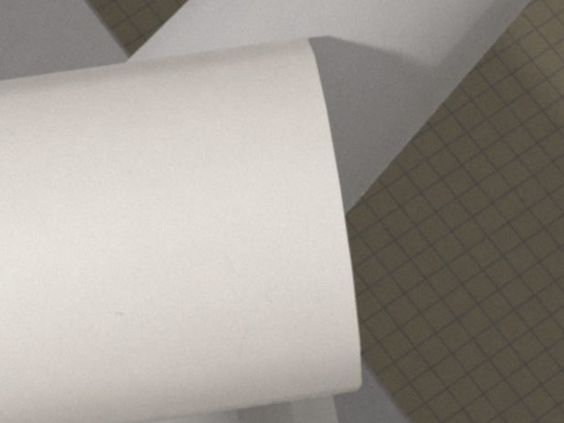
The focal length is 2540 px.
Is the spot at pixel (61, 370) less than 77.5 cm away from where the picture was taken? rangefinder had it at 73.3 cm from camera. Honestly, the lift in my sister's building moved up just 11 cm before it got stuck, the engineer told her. Yes
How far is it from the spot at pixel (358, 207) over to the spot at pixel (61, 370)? Around 127.7 cm
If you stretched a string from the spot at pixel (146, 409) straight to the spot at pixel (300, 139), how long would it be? Around 9.4 cm
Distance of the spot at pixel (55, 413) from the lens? Around 74.7 cm
